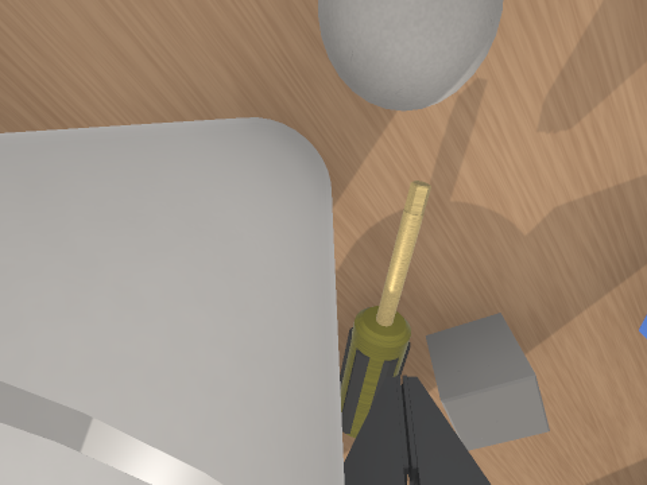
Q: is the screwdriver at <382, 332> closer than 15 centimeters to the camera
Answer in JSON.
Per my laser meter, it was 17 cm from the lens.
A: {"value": false}
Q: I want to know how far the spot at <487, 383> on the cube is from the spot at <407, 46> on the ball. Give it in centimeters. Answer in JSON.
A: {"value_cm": 15.5}
